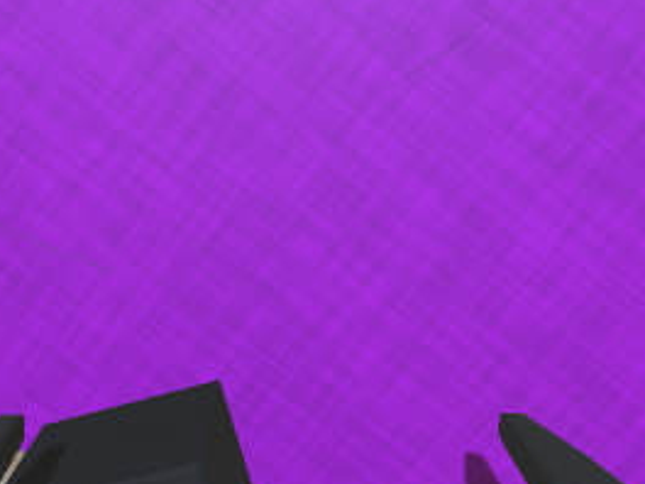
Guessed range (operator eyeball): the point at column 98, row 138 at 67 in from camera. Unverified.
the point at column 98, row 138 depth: 6.3 in
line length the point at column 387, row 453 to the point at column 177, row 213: 2.2 in
